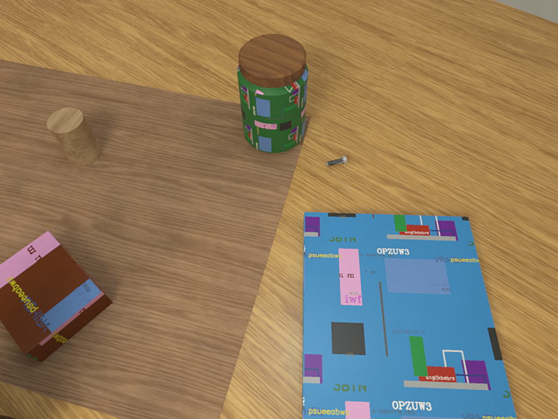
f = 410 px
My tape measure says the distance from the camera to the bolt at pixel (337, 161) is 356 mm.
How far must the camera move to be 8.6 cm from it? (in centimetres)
27 cm

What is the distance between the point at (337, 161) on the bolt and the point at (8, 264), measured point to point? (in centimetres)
26.2 cm

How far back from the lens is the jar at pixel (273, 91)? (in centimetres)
30.5 cm

